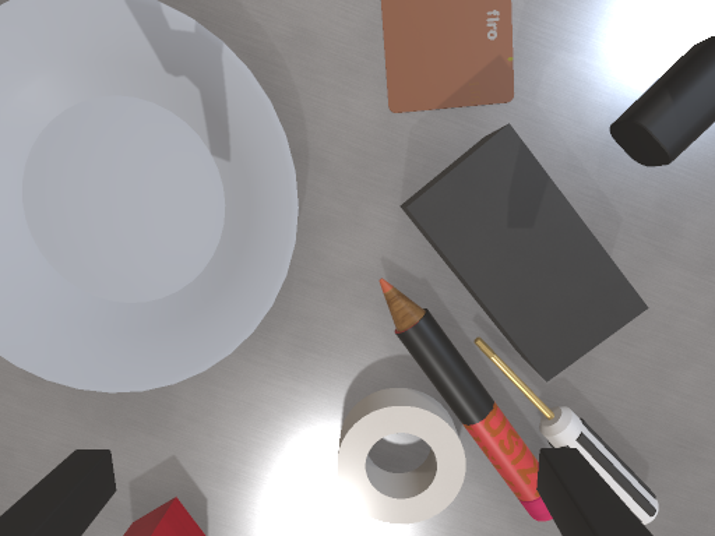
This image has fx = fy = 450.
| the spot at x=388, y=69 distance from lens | 7.5 inches |
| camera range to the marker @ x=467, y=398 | 7.6 inches |
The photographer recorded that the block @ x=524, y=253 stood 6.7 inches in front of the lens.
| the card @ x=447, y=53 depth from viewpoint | 7.6 inches |
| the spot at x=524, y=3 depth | 7.5 inches |
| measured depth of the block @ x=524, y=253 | 6.7 inches |
